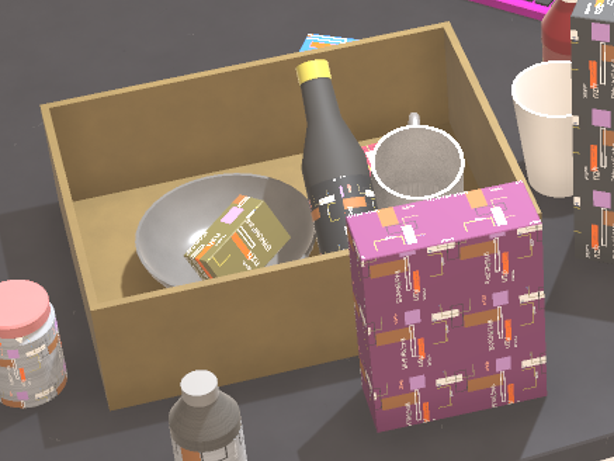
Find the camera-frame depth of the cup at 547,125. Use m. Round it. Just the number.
2.3
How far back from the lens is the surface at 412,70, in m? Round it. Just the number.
2.4
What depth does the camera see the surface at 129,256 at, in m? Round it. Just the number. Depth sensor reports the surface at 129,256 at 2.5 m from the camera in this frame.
2.5
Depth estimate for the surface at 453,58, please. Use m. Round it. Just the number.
2.5
